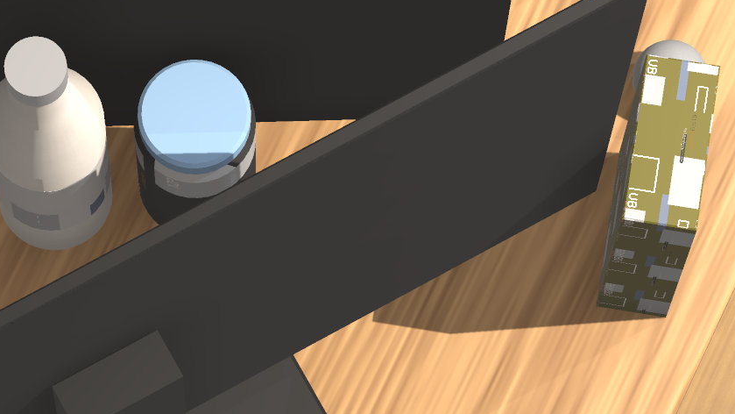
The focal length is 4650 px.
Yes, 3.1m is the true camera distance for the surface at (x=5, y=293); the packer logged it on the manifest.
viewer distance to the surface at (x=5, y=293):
3.1m
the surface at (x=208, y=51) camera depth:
3m
